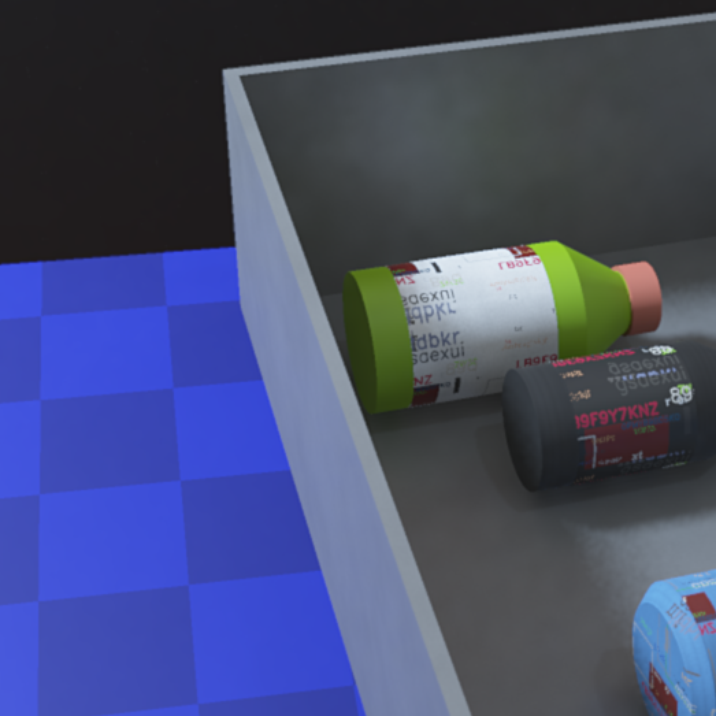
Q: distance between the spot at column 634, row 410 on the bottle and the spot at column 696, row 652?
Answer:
12.8 cm
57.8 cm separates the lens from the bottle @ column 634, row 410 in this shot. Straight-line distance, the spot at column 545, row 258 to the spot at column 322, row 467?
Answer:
14.9 cm
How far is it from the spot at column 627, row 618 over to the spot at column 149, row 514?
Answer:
18.9 cm
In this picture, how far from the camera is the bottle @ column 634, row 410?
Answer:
57.8 cm
